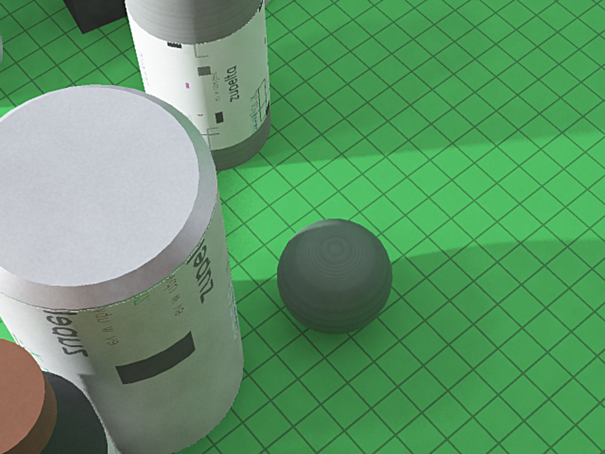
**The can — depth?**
243 mm

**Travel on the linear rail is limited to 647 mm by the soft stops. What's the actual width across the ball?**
38 mm

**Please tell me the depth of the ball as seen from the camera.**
335 mm

